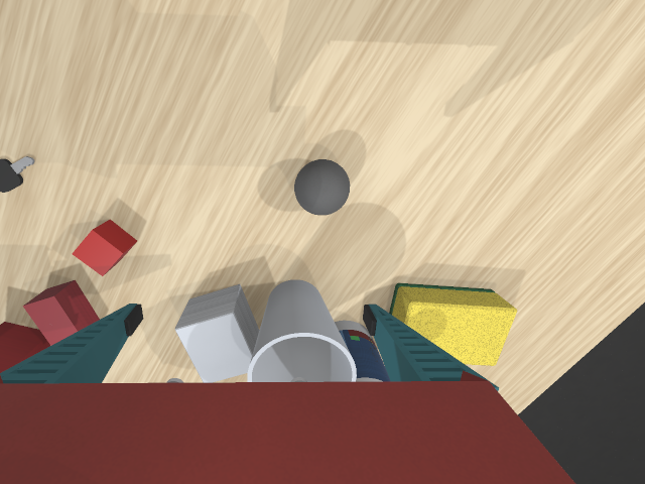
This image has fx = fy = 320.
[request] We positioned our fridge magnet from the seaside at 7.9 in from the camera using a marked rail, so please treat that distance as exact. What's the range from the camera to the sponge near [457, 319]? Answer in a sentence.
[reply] The distance between the lens and the sponge near [457, 319] is 11.5 in.
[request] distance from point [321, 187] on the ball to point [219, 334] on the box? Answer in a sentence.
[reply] The straight-line distance between point [321, 187] on the ball and point [219, 334] on the box is 5.7 in.
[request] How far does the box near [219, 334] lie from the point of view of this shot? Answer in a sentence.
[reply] The distance between the lens and the box near [219, 334] is 9.9 in.
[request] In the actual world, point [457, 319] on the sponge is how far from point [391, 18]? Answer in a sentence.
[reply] From point [457, 319] on the sponge to point [391, 18] it is 9.5 in.
